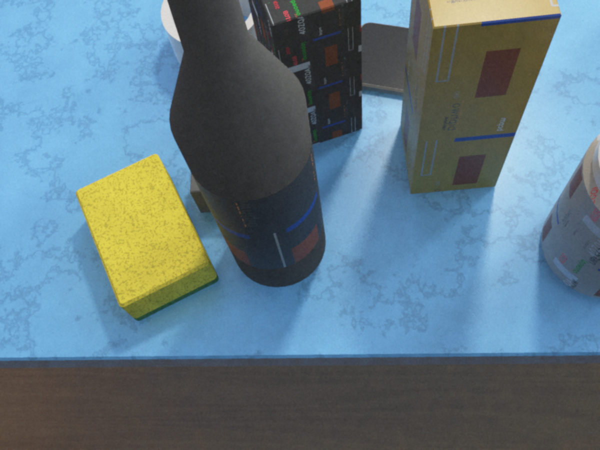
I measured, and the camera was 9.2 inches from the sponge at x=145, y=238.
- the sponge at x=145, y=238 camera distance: 9.2 inches.
